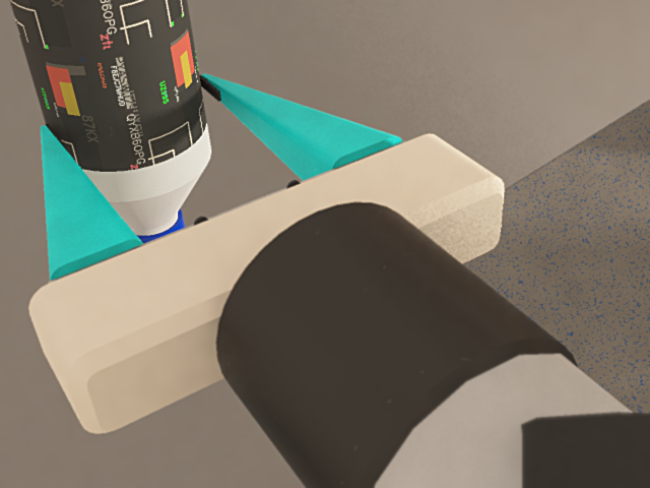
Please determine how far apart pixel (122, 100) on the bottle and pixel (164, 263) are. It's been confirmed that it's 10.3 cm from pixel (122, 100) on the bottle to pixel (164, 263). 10.3 cm.
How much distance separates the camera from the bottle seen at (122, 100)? 32.5 cm.
